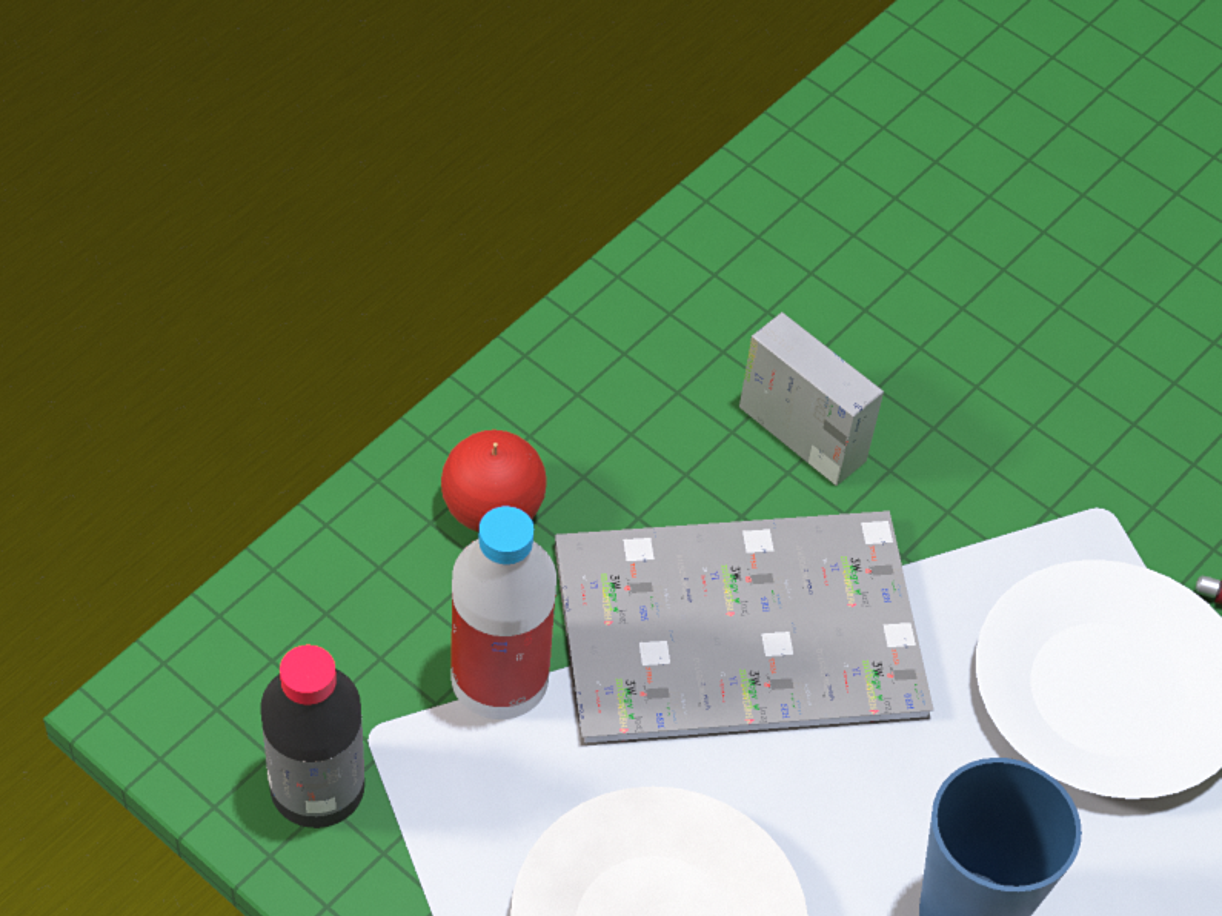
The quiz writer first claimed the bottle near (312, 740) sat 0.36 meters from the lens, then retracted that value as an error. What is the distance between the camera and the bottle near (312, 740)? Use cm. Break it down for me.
Physical size ≈ 5.4 cm
Edges: (265, 740), (362, 733)
Size in pixels = √((362 − 265)² + (740 − 733)²) = 97 px
Focal length ≈ 2480 px
Depth = focal length × physical size / size in pixels = 2480 × 5.4 / 97 = 138.1 cm
